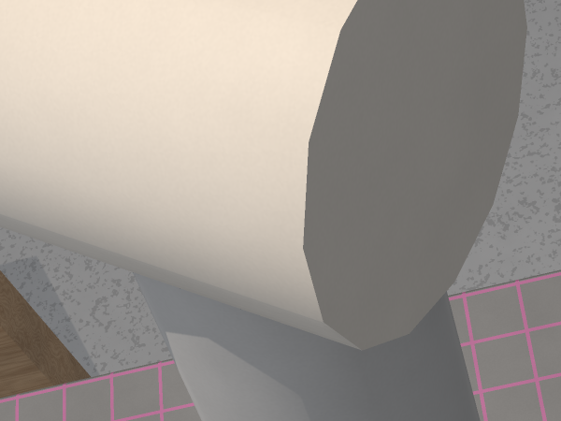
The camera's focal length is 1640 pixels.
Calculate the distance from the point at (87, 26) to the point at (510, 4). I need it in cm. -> approximately 8.5 cm
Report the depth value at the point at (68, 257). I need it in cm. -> approximately 211.7 cm
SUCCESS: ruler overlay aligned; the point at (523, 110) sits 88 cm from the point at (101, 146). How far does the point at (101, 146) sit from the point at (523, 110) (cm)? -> 88 cm
